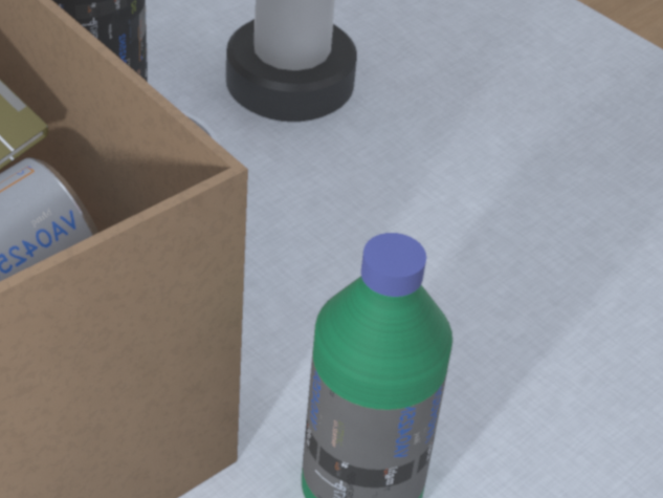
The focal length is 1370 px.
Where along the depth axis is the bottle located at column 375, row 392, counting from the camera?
Roughly 66.5 cm.

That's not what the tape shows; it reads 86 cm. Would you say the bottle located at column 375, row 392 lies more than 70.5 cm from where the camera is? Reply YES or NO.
YES

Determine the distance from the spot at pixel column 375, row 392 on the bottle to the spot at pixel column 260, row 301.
27.9 cm

